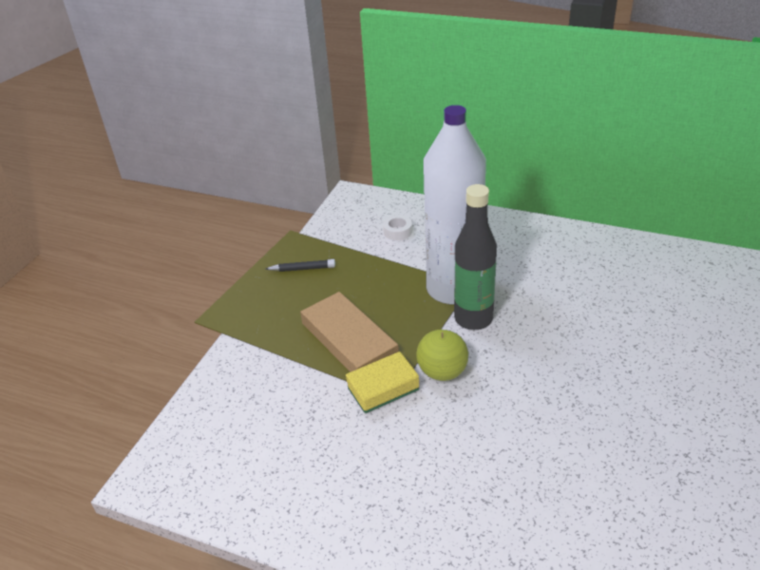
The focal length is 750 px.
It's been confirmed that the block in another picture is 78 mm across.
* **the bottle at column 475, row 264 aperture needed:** 57 mm
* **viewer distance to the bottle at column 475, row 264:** 1052 mm
